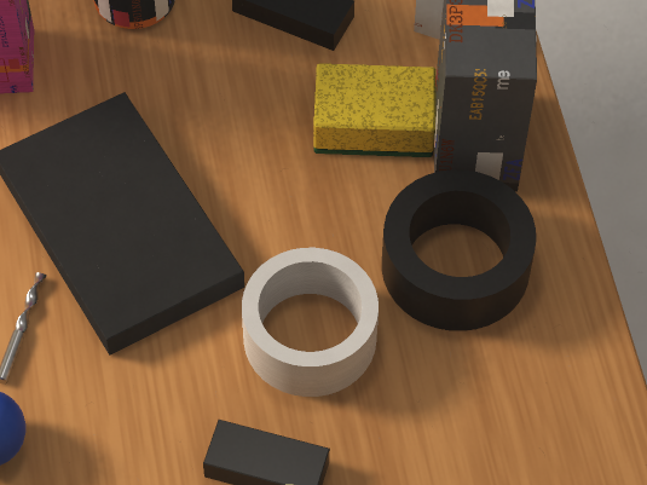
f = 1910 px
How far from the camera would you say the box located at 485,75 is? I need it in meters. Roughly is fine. Approximately 1.4 m.
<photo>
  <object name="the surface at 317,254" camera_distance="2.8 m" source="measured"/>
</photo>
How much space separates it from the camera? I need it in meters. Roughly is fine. 2.8 m, as you mentioned.
